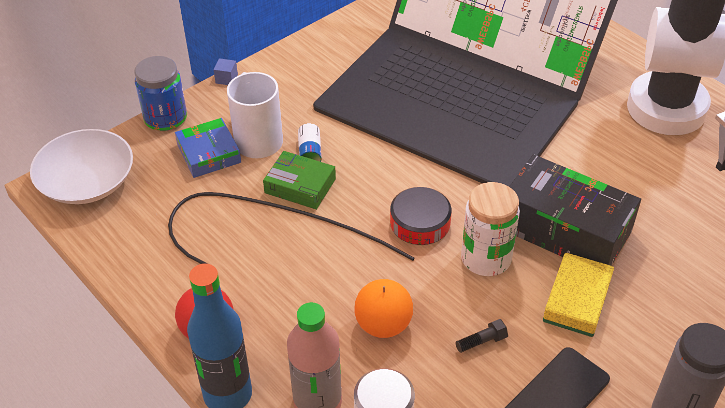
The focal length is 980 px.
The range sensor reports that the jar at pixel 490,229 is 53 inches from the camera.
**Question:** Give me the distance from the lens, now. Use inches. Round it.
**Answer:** 53

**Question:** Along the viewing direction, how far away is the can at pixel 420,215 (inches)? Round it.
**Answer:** 57

